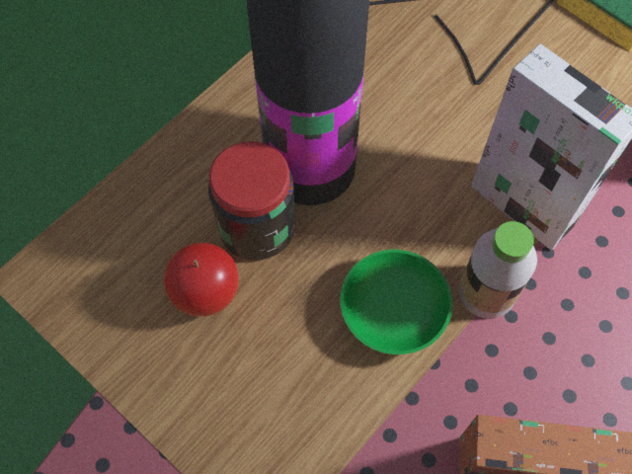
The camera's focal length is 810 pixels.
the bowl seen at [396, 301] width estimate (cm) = 9.6
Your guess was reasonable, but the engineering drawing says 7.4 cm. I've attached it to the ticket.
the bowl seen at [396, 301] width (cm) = 7.4
